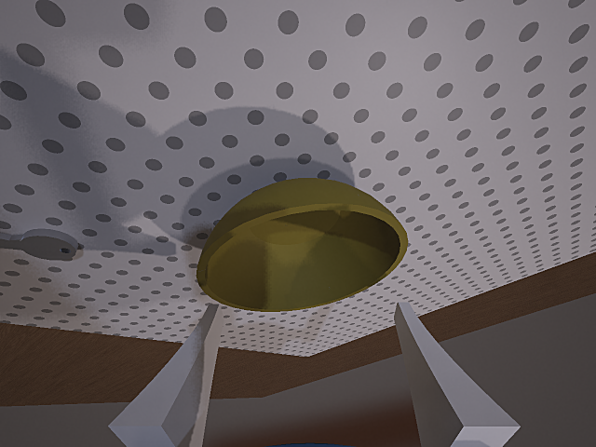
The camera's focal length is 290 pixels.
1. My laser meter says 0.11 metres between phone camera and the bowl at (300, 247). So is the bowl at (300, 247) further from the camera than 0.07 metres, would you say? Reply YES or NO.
YES
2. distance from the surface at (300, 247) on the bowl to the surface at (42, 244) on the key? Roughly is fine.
0.08 metres
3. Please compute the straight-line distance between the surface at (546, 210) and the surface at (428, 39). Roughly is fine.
0.11 metres
